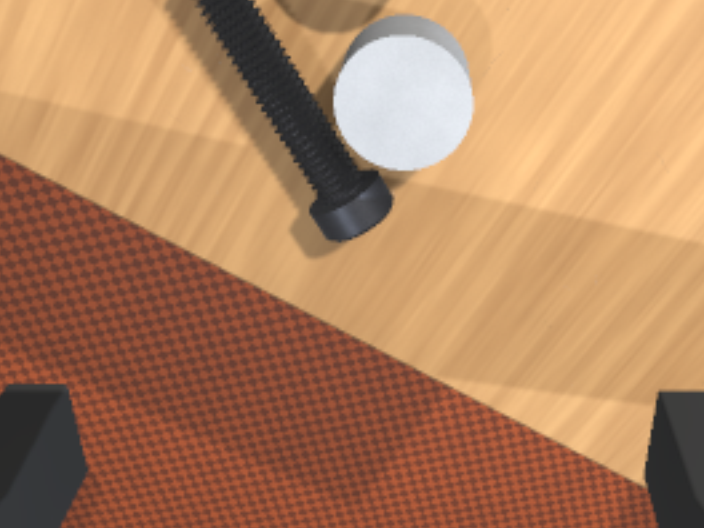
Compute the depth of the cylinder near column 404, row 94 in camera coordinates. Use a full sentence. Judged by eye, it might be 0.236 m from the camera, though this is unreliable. The camera sees the cylinder near column 404, row 94 at a depth of 0.31 m.
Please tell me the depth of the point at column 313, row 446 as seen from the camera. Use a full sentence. The distance from the camera to the point at column 313, row 446 is 1.27 m.
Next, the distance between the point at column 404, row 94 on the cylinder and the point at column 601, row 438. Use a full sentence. The distance from the point at column 404, row 94 on the cylinder to the point at column 601, row 438 is 0.2 m.
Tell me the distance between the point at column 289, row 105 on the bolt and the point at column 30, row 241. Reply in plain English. Straight-line distance, the point at column 289, row 105 on the bolt to the point at column 30, row 241: 0.904 m.
